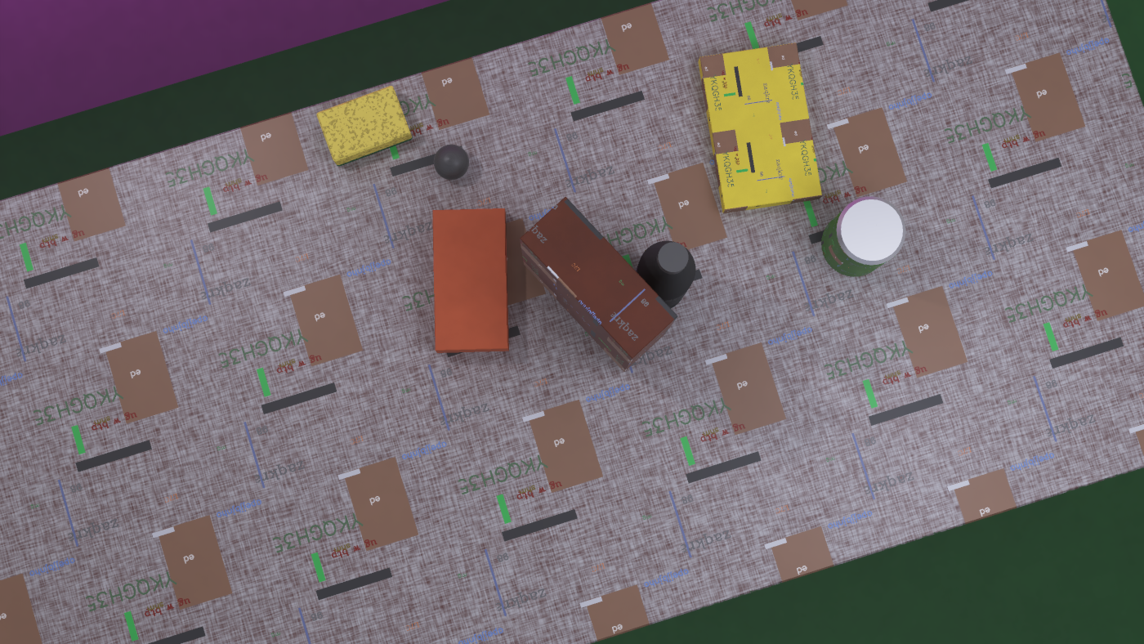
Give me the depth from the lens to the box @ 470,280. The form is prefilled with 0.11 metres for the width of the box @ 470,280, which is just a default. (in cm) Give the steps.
Physical size ≈ 8.0 cm
Opposite edges: (434, 281), (507, 279)
Size in pixels = √((507 − 434)² + (281 − 279)²) = 73 px
Focal length ≈ 1630 px
Distance = focal length × physical size ÷ size in pixels = 1630 × 8.0 ÷ 73 = 178.6 cm
